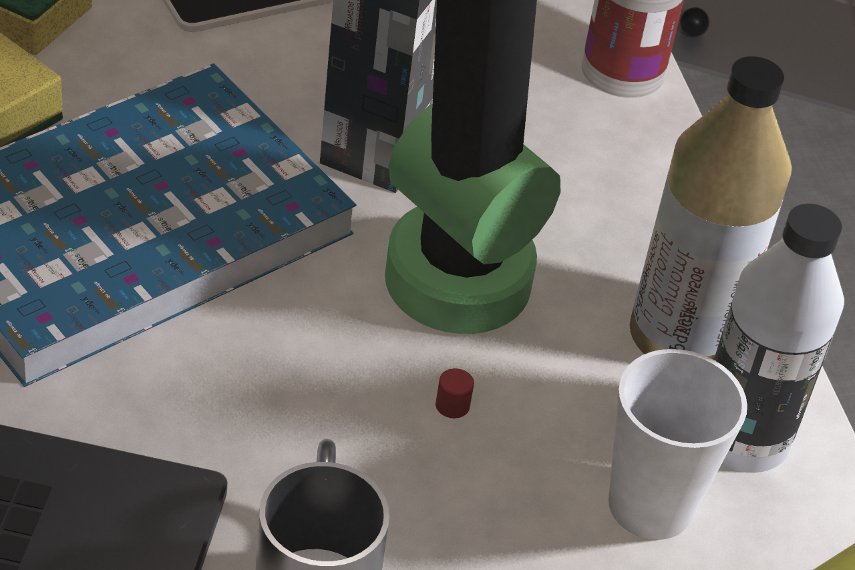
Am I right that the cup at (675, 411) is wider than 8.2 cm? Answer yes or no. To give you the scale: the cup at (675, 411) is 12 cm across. Yes
